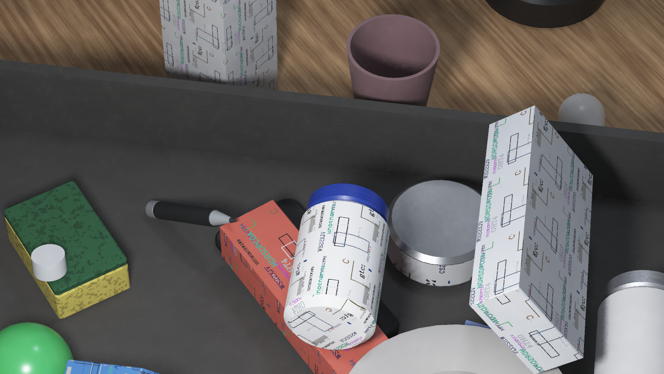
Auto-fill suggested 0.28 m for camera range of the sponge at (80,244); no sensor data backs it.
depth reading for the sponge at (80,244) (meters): 1.38
